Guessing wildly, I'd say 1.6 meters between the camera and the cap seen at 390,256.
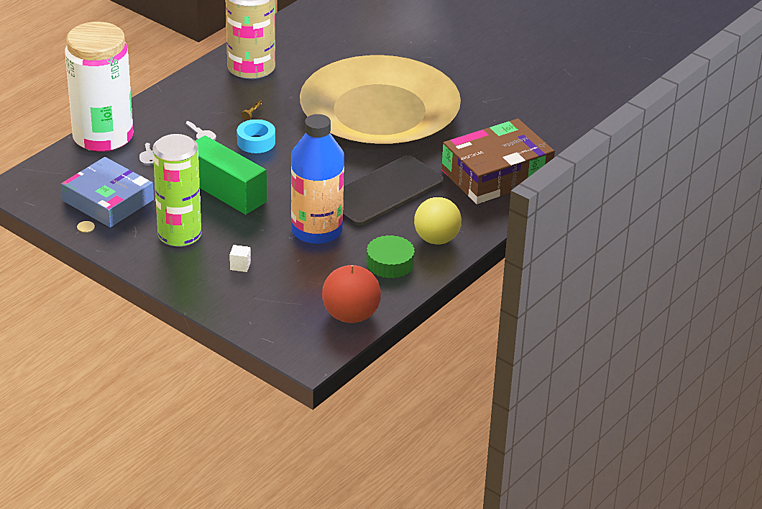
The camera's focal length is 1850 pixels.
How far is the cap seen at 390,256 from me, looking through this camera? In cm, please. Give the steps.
Real span ≈ 5.5 cm
Endpoints: (366, 256), (413, 256)
Apparent span = 413 - 366 = 47 px
Depth = focal length * real span / apparent span = 1850 * 5.5 / 47 = 216.5 cm
